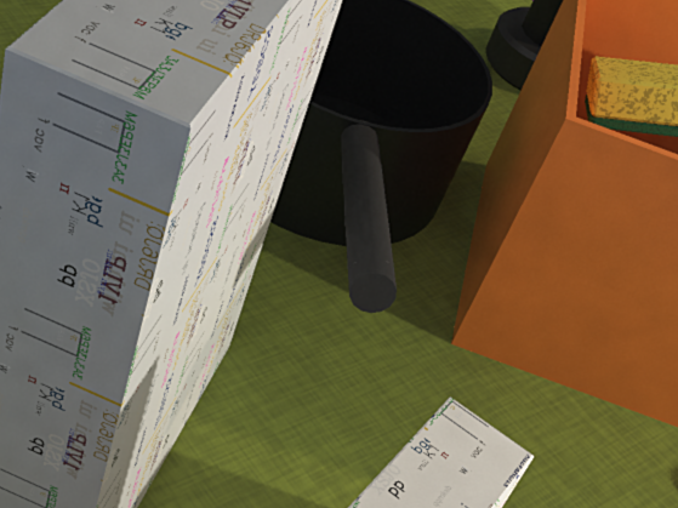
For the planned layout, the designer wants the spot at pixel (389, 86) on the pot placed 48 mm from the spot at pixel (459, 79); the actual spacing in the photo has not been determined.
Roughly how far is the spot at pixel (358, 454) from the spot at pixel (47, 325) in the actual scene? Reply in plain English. Straight line: 269 mm.
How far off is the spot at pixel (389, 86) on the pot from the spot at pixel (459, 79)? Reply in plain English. It comes to 65 mm.
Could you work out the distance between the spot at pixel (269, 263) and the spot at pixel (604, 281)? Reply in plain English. About 199 mm.
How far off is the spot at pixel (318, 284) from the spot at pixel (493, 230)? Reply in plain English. Approximately 110 mm.
